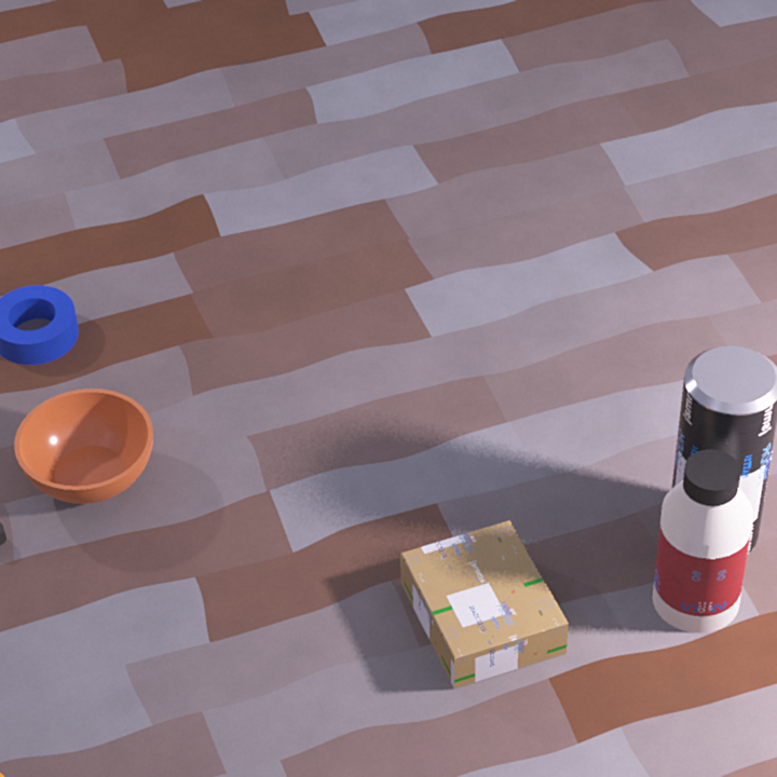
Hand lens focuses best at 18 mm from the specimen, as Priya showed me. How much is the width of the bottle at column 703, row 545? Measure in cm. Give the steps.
Distance from the camera ≈ 114.0 cm
Edges: (659, 536), (748, 546)
Span in pixels = √((748 - 659)² + (546 - 536)²) = 90 px
Focal length ≈ 2070 px
True span = distance from the camera · span in pixels / focal length = 114.0 · 90 / 2070 = 5.0 cm
